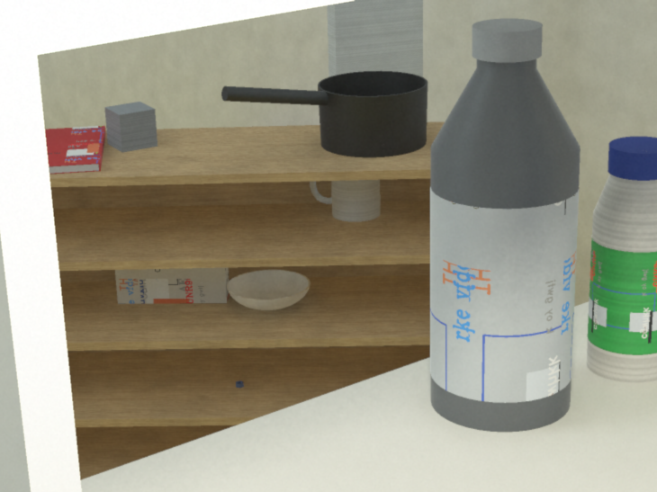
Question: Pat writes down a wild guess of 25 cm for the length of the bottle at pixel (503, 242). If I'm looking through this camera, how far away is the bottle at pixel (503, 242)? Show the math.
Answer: True span ≈ 18.5 cm
Endpoints: (505, 19), (505, 432)
Span in the image = 432 - 19 = 413 px
Focal length ≈ 1430 px
Distance from the camera = focal length × true span / span in the image = 1430 × 18.5 / 413 = 64.1 cm
